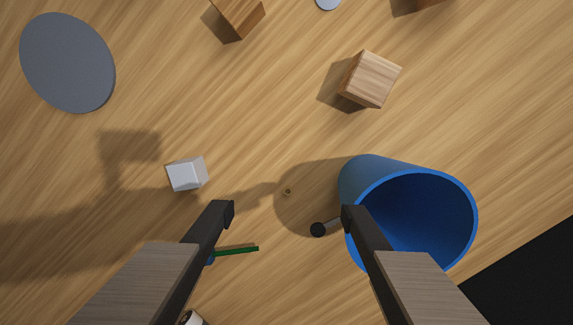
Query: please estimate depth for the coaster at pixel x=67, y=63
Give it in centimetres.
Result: The depth is 22 centimetres.
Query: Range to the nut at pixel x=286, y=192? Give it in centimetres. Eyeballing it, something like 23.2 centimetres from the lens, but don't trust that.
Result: The depth is 25.2 centimetres.
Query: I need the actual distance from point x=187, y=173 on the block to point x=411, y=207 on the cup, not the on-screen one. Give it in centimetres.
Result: Around 22 centimetres, point to point.
